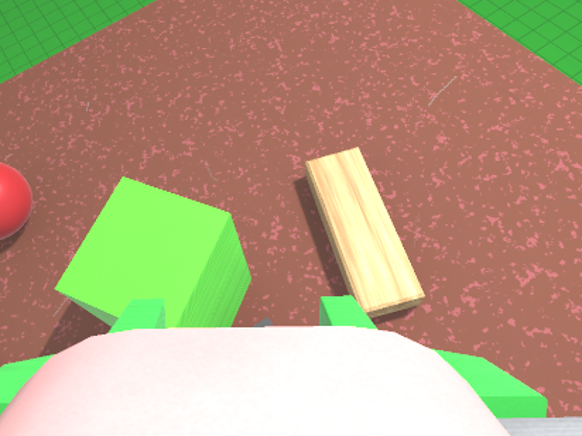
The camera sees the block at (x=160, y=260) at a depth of 7 inches.
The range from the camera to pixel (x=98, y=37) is 13 inches.
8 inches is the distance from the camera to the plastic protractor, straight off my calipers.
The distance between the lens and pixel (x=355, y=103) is 11 inches.
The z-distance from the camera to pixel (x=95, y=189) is 10 inches.
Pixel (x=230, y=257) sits 8 inches from the camera.
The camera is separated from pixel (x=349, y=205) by 9 inches.
